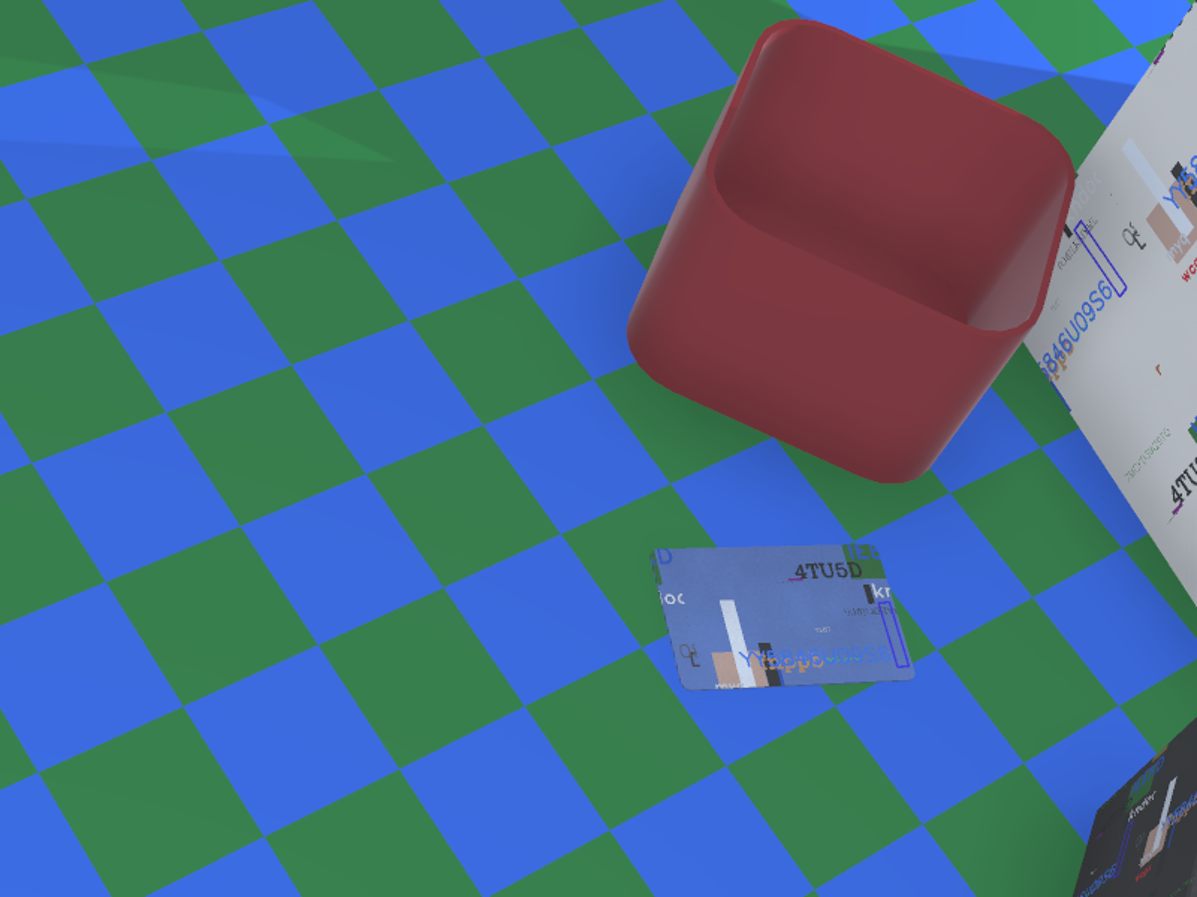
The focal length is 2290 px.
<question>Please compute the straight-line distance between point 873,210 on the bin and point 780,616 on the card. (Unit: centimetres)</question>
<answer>Approx. 18.3cm</answer>
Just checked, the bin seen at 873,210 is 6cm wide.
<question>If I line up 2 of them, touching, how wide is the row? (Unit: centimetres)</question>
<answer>12cm</answer>
